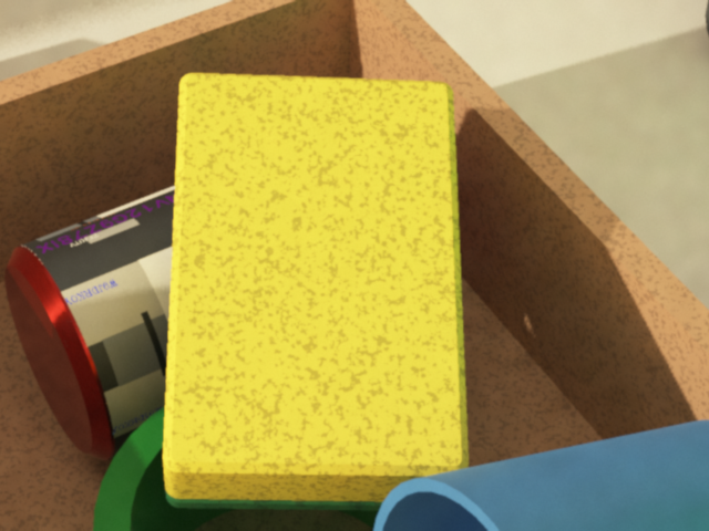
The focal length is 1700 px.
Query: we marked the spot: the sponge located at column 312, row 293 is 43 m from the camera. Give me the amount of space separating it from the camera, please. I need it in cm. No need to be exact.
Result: That 43 m doesn't fit this picture. I'd estimate 43 centimetres.
